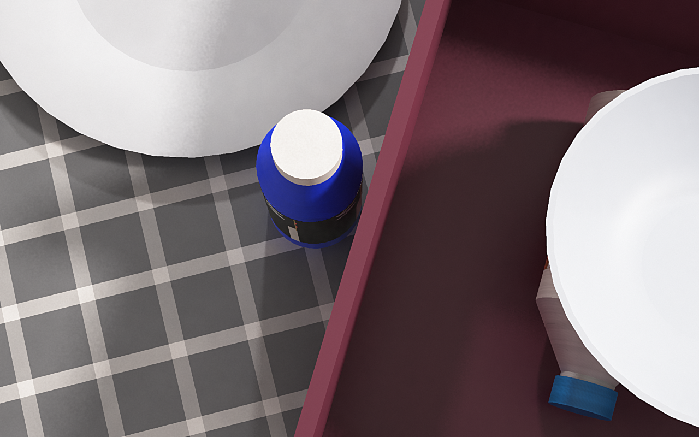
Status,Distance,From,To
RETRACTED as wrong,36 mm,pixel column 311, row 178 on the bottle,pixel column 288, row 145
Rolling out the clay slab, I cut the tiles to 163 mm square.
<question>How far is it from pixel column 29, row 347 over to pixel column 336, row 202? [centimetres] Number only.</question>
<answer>18.8</answer>
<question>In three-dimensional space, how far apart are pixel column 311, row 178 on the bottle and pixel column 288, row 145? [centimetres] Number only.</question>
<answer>1.7</answer>
